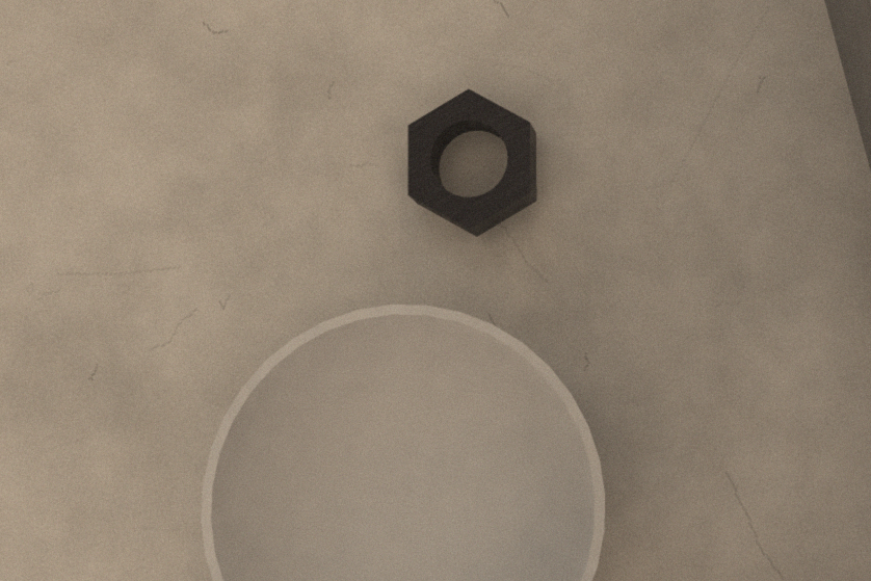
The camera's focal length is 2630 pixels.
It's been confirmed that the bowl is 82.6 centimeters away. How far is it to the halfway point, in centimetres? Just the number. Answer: 41.3
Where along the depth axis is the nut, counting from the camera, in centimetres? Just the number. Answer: 82.9
